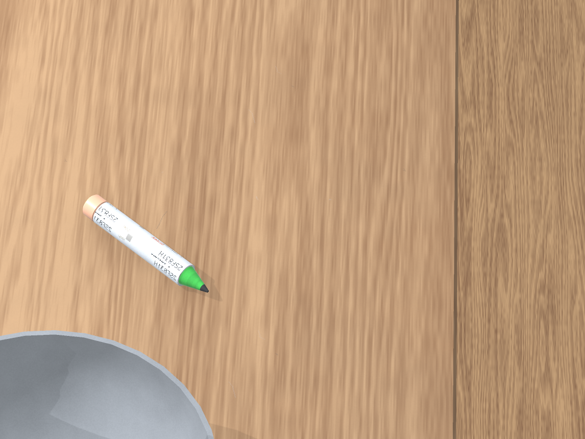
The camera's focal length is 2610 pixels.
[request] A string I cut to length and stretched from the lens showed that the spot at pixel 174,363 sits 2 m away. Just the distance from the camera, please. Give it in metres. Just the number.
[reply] 2
